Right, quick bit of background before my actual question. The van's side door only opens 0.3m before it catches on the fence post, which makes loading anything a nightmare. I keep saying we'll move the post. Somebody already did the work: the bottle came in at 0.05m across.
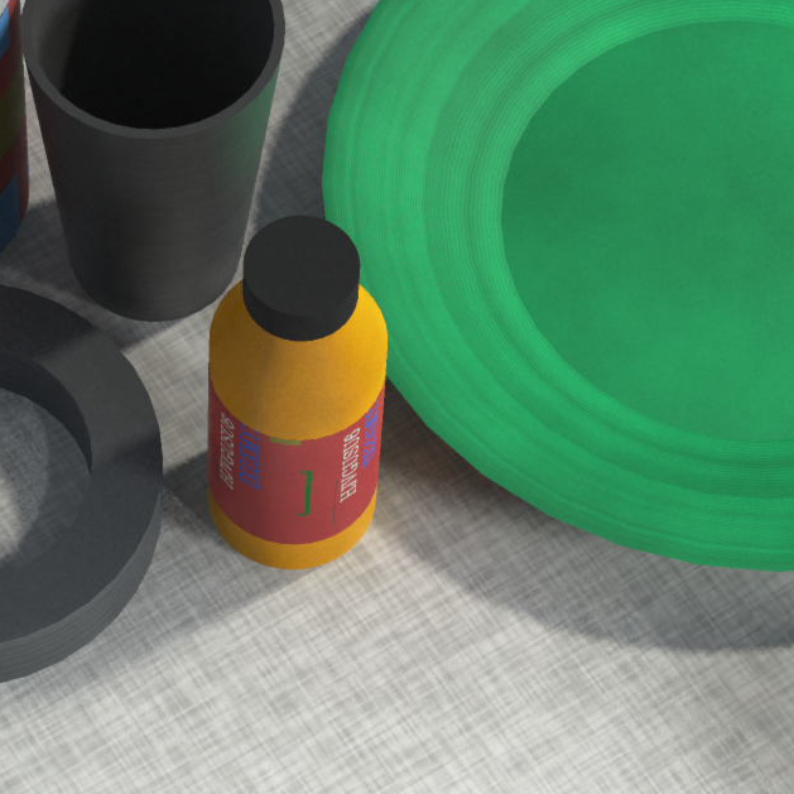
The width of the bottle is 0.05m.
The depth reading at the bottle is 1.32m.
